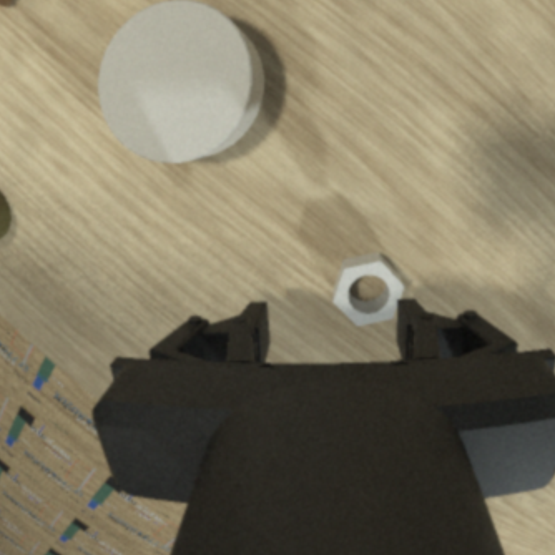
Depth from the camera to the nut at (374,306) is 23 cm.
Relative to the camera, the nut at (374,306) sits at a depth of 23 cm.
